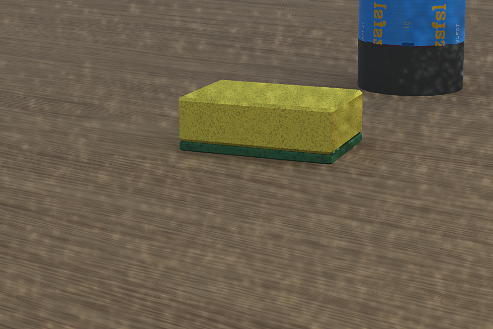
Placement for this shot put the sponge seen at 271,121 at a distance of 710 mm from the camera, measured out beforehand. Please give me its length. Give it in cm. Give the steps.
Depth ≈ 71.0 cm (from the question)
Edge pixels: (179, 115), (361, 128)
Apparent size = √((361 - 179)² + (128 - 115)²) = 182 px
Focal length ≈ 1110 px
Physical size = depth × apparent size / focal length = 71.0 × 182 / 1110 = 11.6 cm
